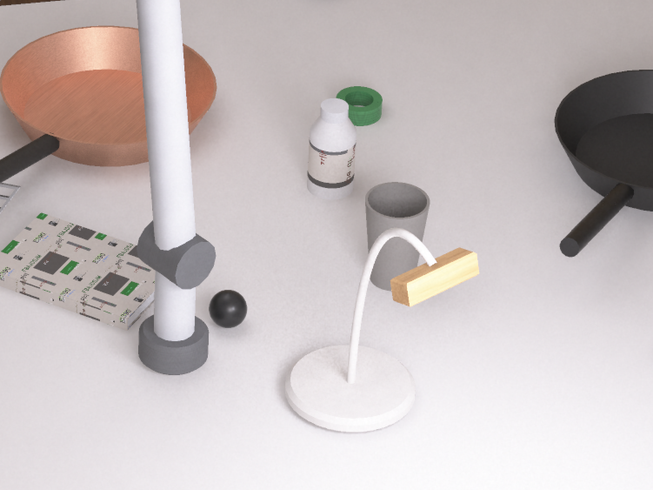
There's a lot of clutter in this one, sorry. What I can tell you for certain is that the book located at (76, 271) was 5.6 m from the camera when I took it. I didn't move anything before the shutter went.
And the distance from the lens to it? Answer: 5.6 m.
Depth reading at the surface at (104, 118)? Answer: 5.9 m.
